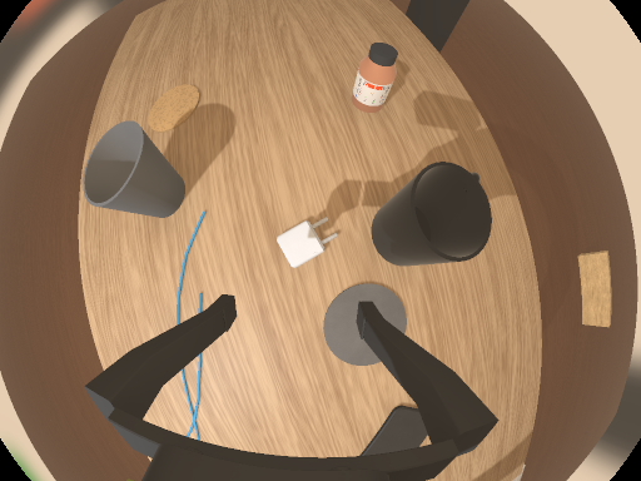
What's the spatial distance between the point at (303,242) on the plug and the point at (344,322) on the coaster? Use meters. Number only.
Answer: 0.093
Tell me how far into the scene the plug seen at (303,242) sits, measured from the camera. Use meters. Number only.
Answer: 0.23
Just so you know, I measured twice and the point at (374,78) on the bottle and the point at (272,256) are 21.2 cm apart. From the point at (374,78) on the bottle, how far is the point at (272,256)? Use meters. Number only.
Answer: 0.212
